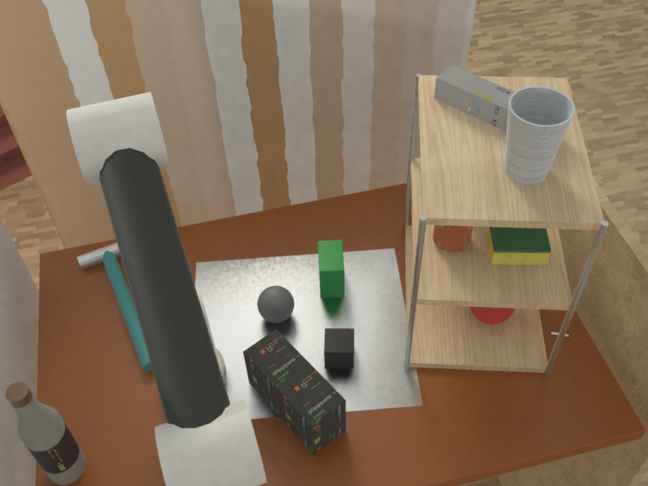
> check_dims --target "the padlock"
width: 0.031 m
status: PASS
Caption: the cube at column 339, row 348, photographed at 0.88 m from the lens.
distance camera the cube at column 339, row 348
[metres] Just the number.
0.88
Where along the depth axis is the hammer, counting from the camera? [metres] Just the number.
0.966
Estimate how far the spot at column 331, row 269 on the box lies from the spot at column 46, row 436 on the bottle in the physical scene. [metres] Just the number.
0.387
